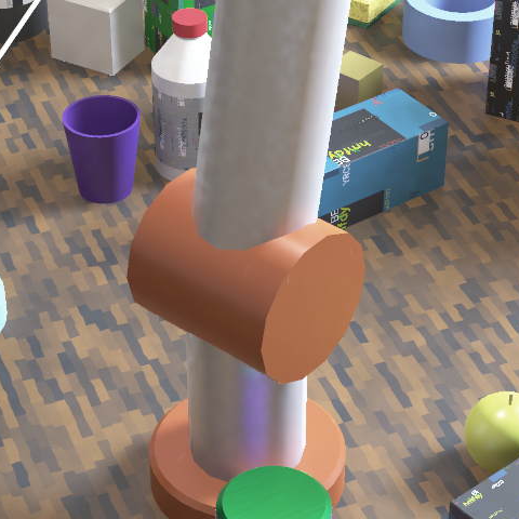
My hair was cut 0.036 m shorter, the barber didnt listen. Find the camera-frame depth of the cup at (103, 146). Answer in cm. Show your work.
Real size ≈ 9.5 cm
Edge pixels: (101, 95), (101, 202)
Apparent size = 202 - 95 = 107 px
Focal length ≈ 1800 px
Distance = focal length * real size / apparent size = 1800 * 9.5 / 107 = 159.8 cm
